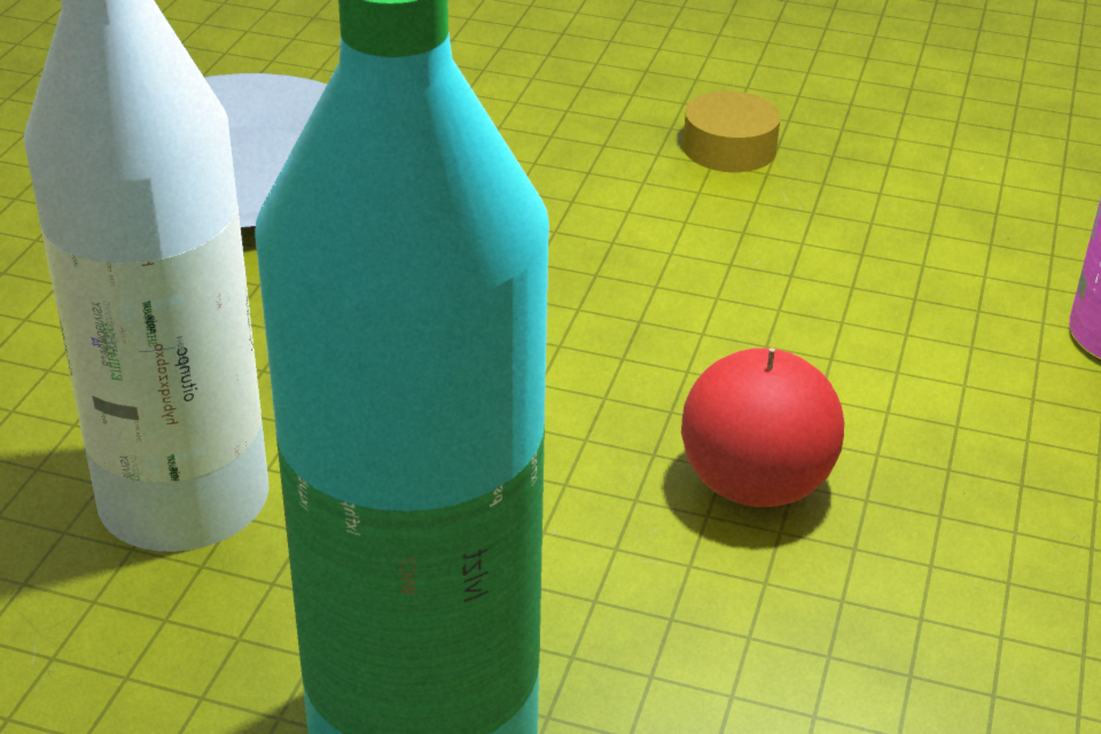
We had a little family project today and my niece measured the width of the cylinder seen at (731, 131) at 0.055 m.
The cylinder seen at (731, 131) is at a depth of 0.992 m.
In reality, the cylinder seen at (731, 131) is 0.055 m wide.
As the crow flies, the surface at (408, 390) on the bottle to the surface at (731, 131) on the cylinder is 0.534 m.
